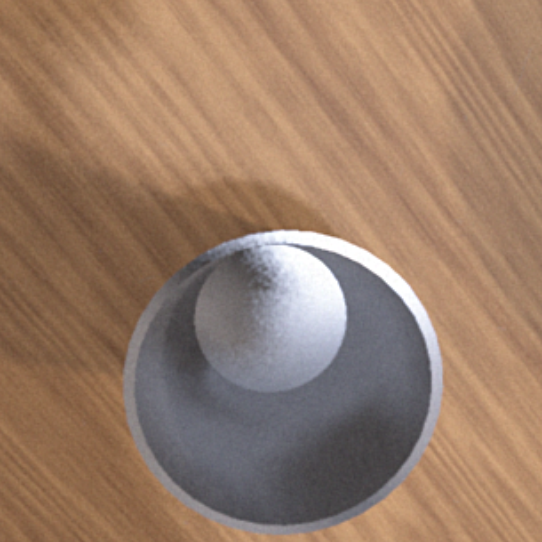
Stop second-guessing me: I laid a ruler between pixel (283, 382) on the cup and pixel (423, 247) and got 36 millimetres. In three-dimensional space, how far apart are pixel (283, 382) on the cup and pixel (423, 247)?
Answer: 36 millimetres
